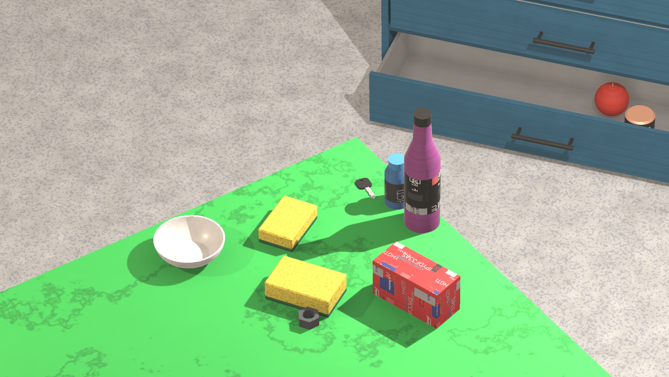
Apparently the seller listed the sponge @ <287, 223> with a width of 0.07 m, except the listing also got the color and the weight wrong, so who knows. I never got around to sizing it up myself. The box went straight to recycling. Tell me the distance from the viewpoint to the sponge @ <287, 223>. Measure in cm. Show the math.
Physical span ~ 6.9 cm
Edge pixels: (271, 211), (304, 235)
Apparent span = sqrt((304 - 271)**2 + (235 - 211)**2) = 41 px
Focal length ~ 2910 px
Depth = focal length * physical span / apparent span = 2910 * 6.9 / 41 = 489.7 cm
